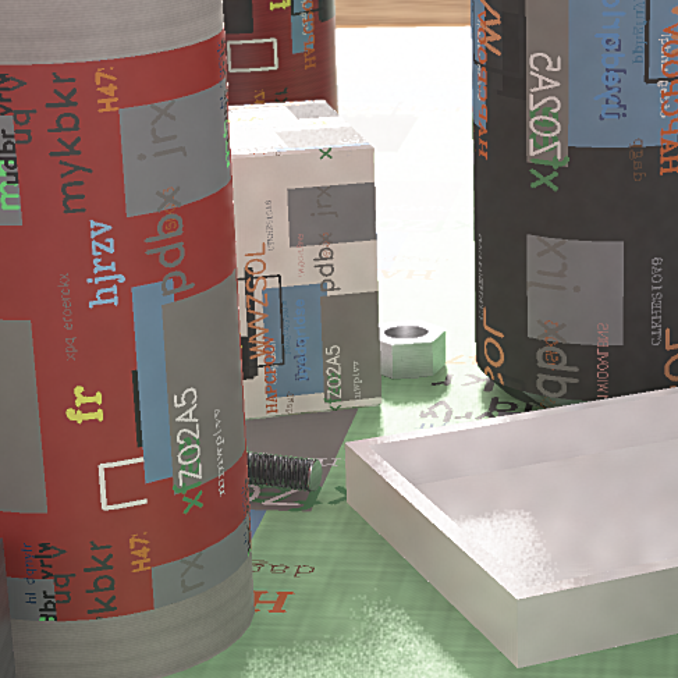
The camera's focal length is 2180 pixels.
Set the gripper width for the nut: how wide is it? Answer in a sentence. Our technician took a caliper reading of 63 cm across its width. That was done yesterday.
I think there's been a mix-up: it looks like 1.8 cm, not 63 cm.

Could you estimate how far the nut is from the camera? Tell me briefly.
Looks like 59 cm.

